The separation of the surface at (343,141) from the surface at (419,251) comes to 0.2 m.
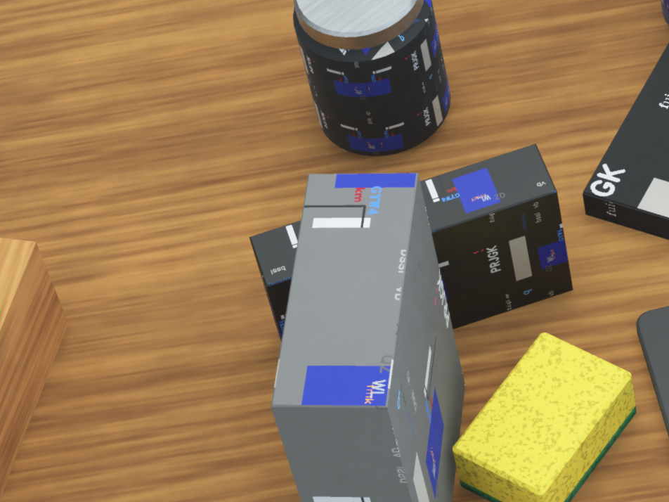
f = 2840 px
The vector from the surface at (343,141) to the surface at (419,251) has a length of 0.2 m.
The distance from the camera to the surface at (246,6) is 1.4 m.
